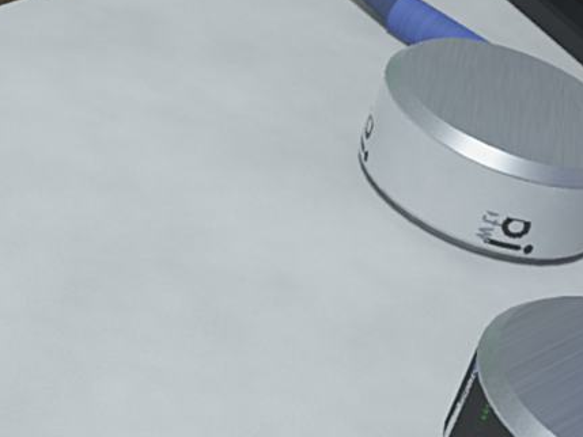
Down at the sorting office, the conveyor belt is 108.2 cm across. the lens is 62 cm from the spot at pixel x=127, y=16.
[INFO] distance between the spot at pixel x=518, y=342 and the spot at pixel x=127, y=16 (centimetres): 23.8
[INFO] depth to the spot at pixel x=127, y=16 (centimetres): 62
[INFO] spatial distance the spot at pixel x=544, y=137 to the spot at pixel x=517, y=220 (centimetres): 3.1
